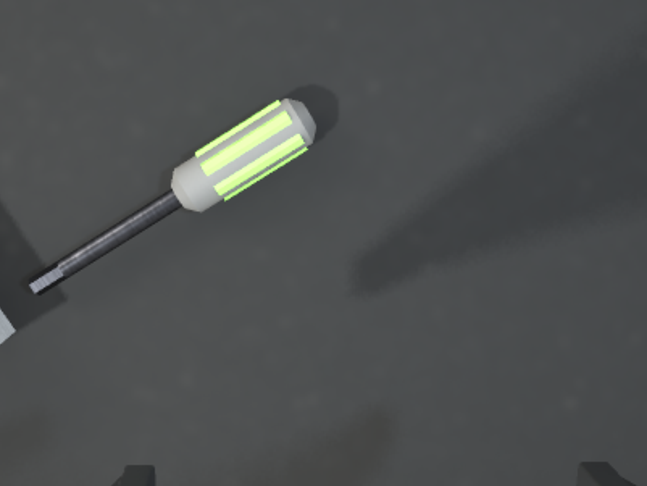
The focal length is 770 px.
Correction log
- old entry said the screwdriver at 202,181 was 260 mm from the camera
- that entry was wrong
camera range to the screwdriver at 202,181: 196 mm
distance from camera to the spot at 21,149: 204 mm
